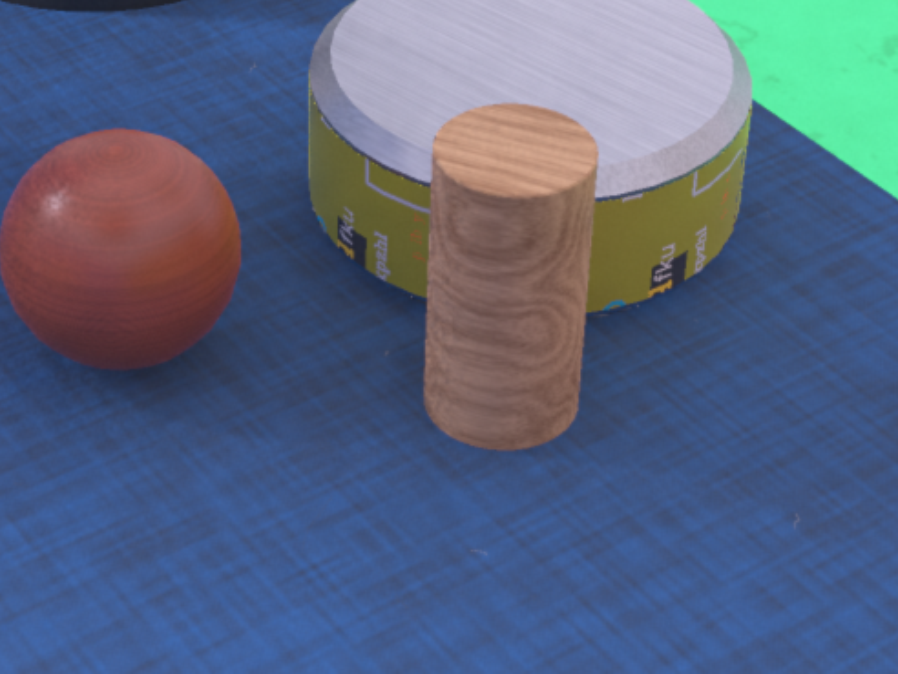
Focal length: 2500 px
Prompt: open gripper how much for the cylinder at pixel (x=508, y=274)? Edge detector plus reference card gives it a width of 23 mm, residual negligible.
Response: 23 mm.

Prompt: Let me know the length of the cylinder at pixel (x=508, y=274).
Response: 52 mm.

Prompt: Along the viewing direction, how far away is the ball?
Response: 367 mm.

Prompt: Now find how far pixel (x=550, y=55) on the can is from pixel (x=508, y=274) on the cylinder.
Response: 65 mm.

